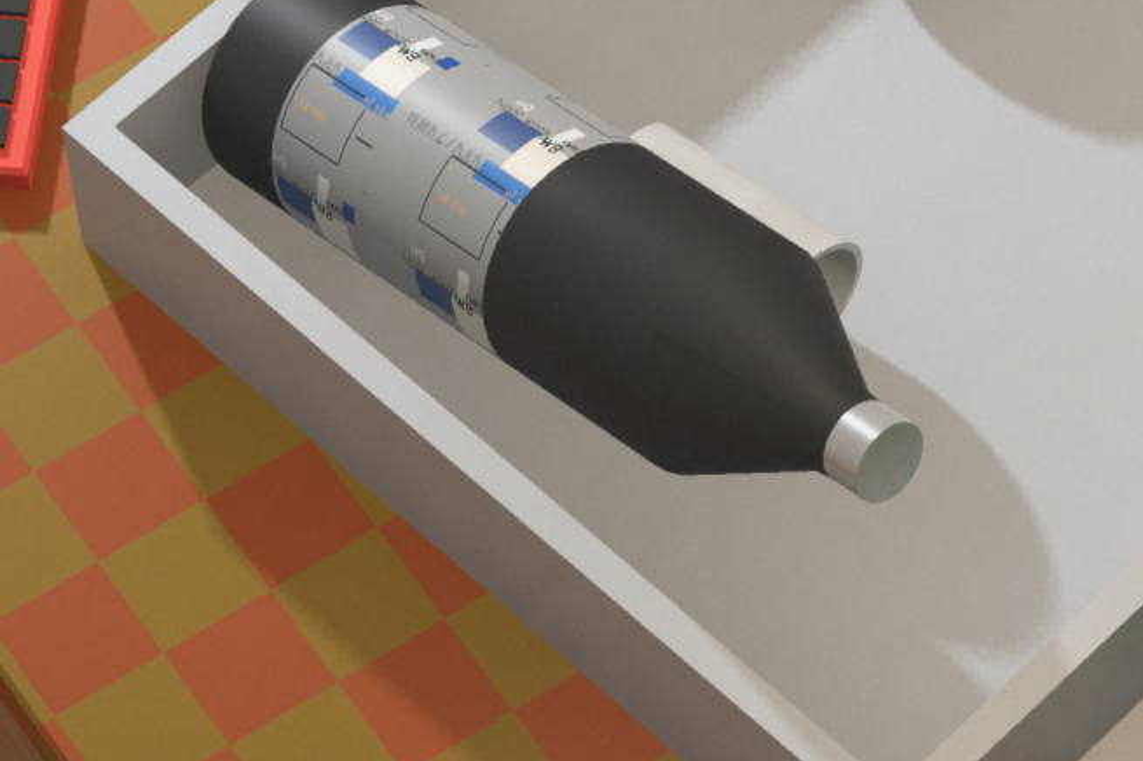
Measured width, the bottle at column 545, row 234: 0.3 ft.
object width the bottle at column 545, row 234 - 0.3 ft
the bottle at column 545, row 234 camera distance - 7.5 ft
